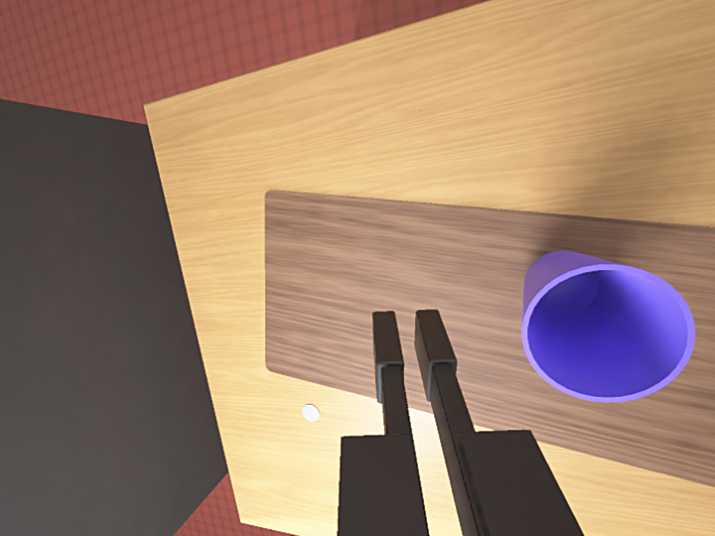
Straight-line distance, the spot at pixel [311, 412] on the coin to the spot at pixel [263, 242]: 207 mm.
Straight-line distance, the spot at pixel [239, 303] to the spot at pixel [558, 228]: 339 mm.
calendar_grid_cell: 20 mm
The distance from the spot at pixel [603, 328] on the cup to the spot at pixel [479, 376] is 120 mm.
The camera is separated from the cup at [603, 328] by 259 mm.
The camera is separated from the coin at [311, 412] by 417 mm.
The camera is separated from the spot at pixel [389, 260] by 344 mm.
